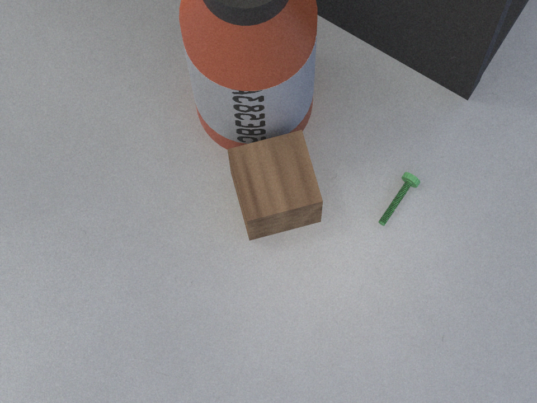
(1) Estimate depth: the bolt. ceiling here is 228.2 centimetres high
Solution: Approx. 48.8 centimetres
